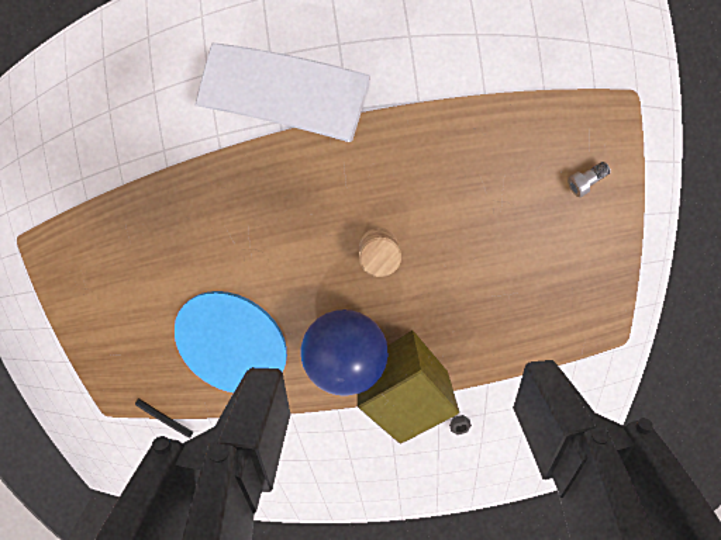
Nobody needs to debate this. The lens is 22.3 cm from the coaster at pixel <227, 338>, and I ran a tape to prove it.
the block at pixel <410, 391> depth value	18.6 cm
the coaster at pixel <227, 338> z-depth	22.3 cm
